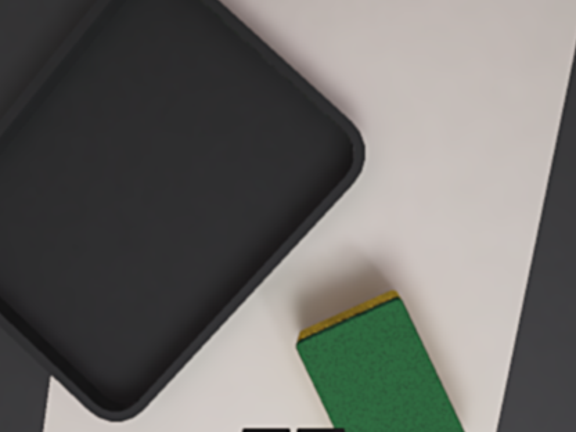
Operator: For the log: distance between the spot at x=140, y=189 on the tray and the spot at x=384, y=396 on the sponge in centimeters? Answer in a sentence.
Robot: That's roughly 17.6 cm.
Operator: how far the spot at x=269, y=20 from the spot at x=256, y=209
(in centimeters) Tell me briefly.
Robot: Estimated: 10.5 cm.
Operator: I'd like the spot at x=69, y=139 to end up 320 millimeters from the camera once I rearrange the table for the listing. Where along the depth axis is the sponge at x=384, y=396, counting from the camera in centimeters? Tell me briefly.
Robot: Looks like 28.9 cm.
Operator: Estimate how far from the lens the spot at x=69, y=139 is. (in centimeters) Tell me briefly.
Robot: Roughly 32.5 cm.
